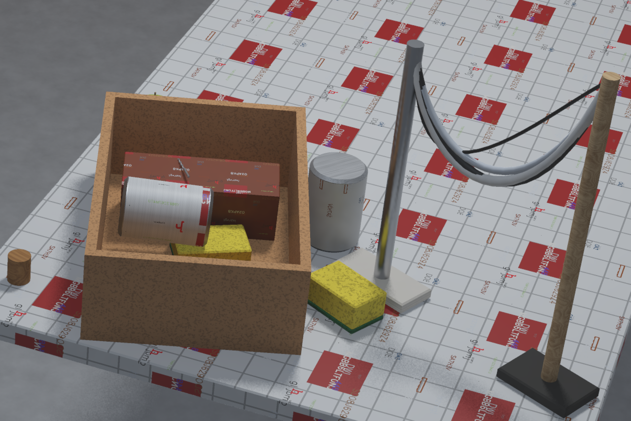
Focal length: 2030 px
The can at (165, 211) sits 246 centimeters from the camera.
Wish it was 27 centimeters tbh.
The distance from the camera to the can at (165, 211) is 246 centimeters.
